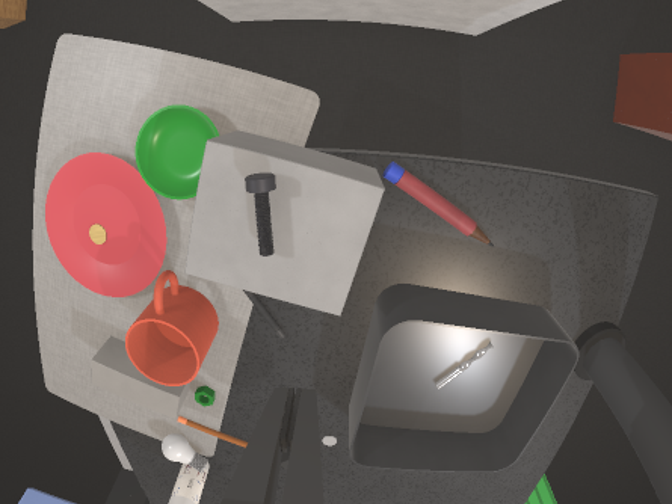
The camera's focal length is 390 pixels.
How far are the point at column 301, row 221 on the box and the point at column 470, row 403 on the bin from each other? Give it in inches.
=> 14.5 inches.
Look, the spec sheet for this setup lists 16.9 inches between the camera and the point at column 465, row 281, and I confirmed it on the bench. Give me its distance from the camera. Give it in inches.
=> 16.9 inches.
